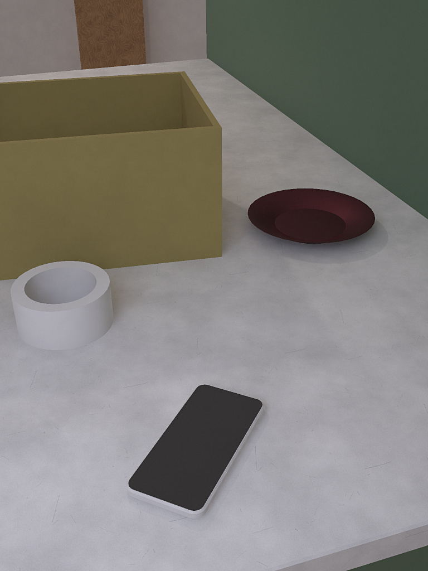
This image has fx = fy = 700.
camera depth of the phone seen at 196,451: 23.1 inches.
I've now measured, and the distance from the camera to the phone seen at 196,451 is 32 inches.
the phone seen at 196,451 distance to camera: 32 inches.
